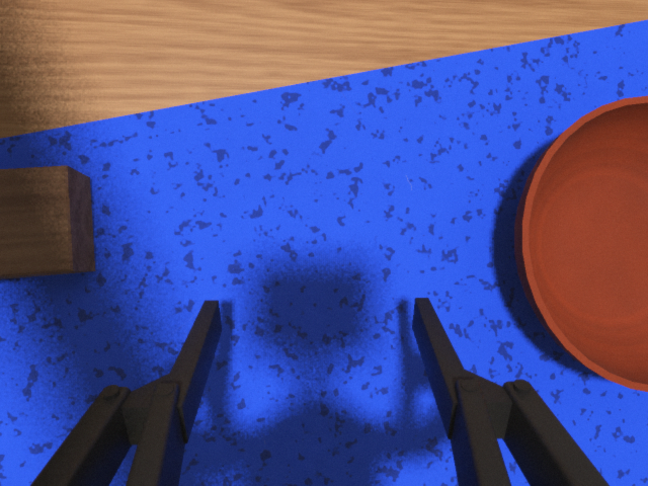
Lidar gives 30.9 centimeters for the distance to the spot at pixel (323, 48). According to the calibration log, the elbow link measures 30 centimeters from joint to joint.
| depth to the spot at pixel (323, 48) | 30.9 centimeters |
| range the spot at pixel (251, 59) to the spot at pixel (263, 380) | 20.5 centimeters |
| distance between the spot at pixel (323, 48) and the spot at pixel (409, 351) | 20.7 centimeters |
